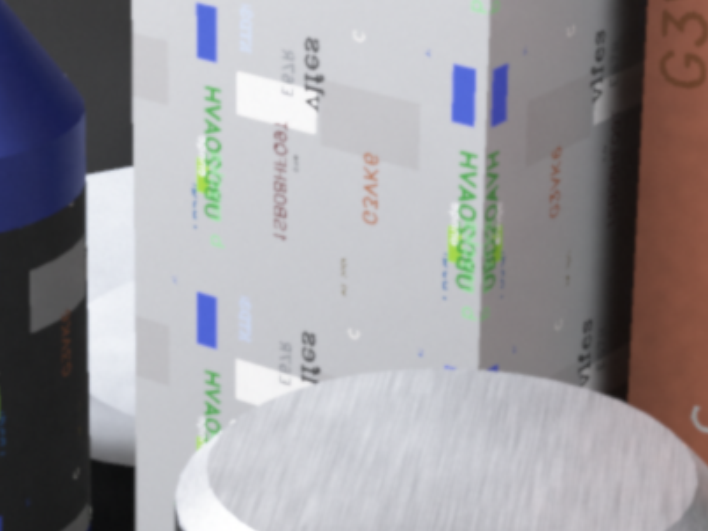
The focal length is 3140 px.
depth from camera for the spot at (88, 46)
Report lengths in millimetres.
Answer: roughly 952 mm
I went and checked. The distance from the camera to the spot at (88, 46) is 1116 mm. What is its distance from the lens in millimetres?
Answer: 1116 mm
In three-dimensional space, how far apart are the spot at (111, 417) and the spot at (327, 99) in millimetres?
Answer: roughly 228 mm
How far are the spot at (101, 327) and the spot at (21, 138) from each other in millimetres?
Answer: roughly 203 mm
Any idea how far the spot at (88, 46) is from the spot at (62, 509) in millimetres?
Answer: roughly 431 mm
